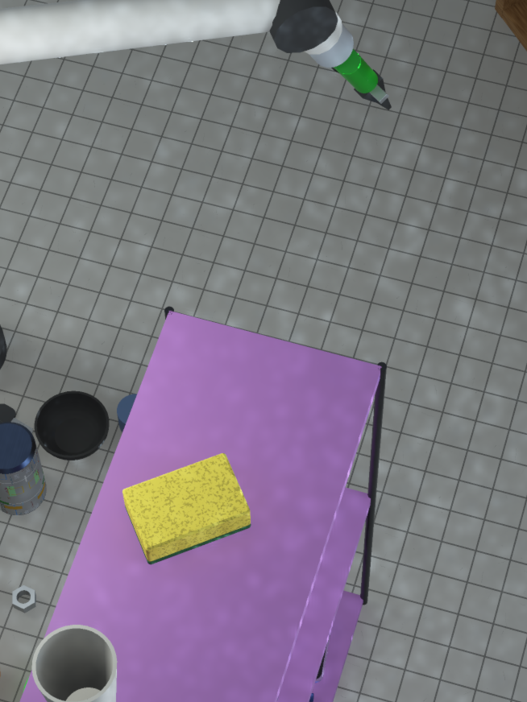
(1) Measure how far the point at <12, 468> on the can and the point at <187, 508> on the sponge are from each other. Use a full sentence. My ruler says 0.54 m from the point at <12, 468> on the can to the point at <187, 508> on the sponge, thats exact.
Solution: The direct distance between the point at <12, 468> on the can and the point at <187, 508> on the sponge works out to 0.54 m.
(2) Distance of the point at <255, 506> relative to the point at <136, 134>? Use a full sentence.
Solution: As the crow flies, the point at <136, 134> to the point at <255, 506> is 0.9 m.
